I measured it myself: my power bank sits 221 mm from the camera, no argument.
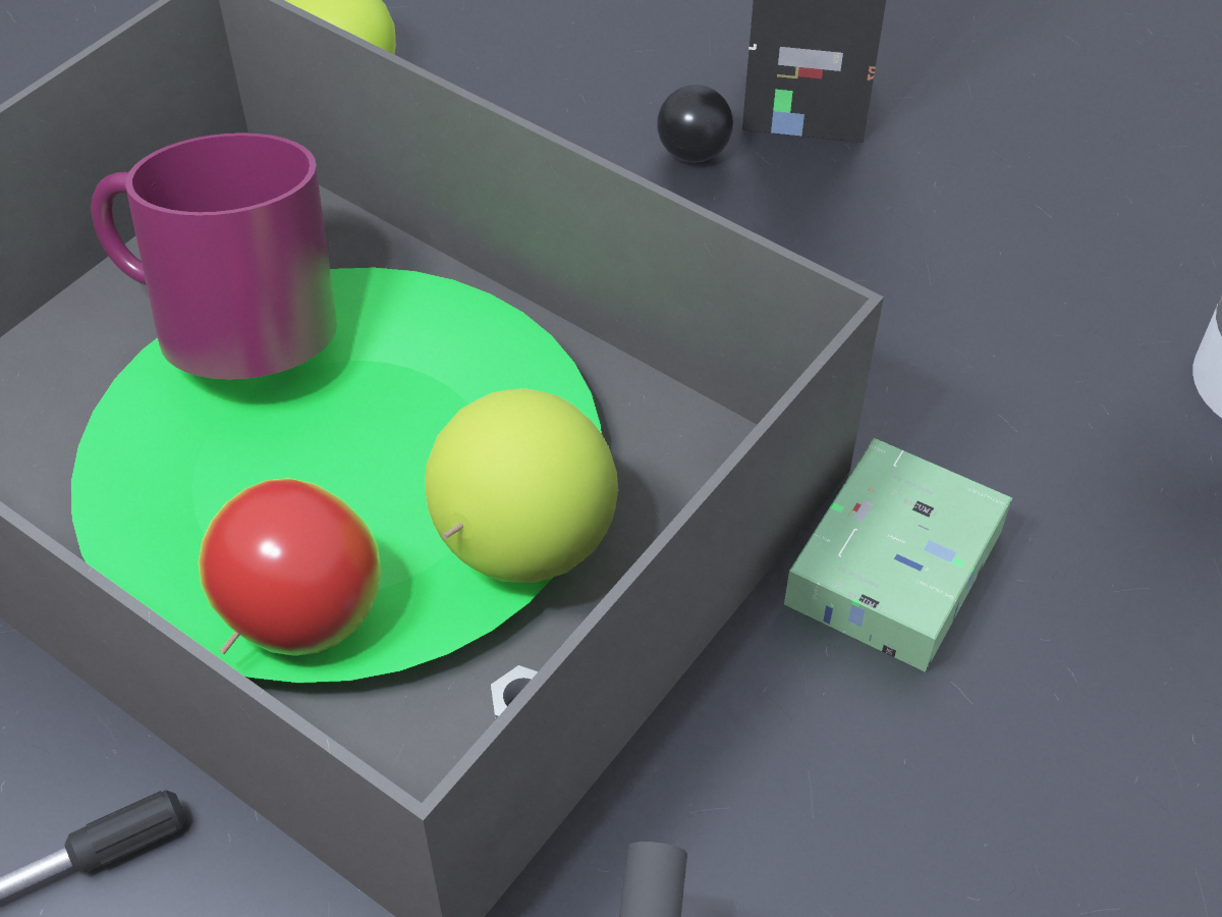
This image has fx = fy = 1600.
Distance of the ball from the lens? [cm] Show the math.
Real size ≈ 4.2 cm
Opposite edges: (657, 123), (732, 123)
Size in the image = 732 - 657 = 75 px
Depth = focal length × real size / size in the image = 1600 × 4.2 / 75 = 89.6 cm
